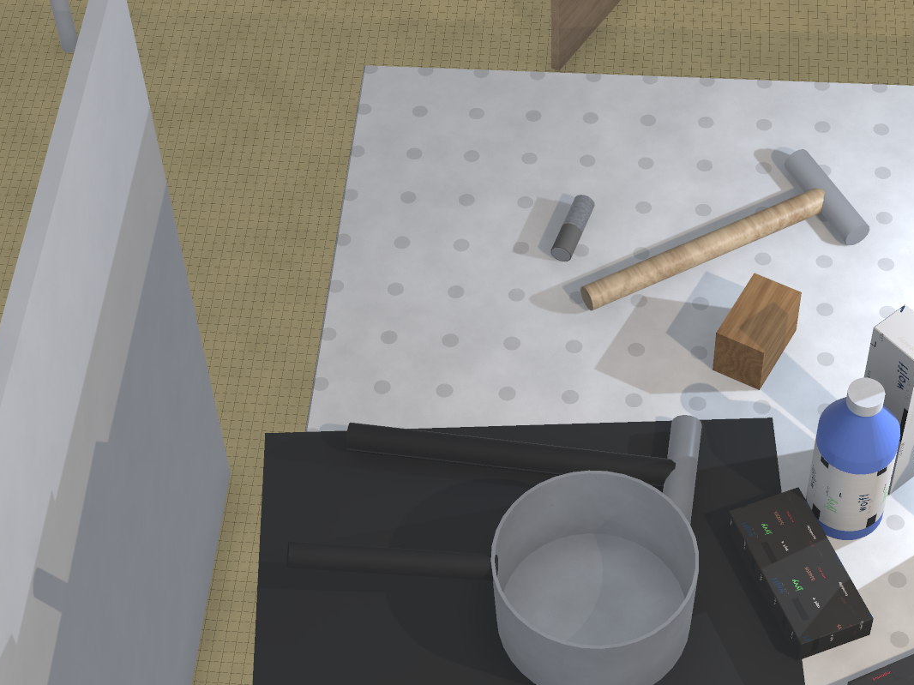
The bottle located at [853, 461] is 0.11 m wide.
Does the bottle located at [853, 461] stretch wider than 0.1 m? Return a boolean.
True

